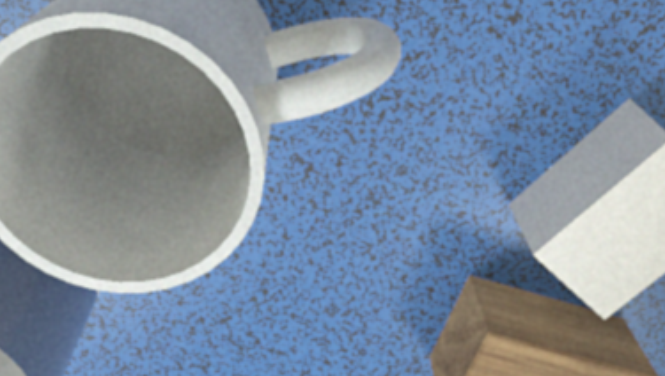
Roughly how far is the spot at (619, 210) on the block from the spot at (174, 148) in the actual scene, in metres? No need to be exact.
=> 0.15 meters
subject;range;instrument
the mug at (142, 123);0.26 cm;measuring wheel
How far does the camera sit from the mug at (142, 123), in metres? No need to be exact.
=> I think there's been a mix-up: it looks like 0.26 meters, not 0.26 cm.
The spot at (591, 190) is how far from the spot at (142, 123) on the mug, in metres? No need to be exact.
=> 0.15 meters
